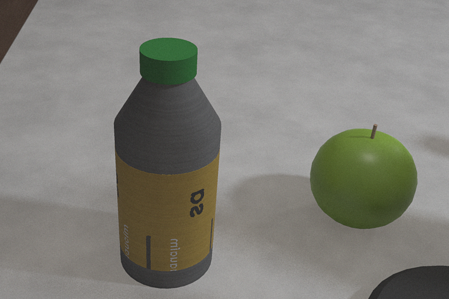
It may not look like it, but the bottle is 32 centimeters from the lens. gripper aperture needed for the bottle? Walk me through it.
Depth = 32.0 cm, as given
Edges: (115, 163), (218, 163)
Size in the image = 218 − 115 = 103 px
Focal length ≈ 570 px
Physical size = depth × size in the image ÷ focal length = 32.0 × 103 ÷ 570 = 5.8 cm
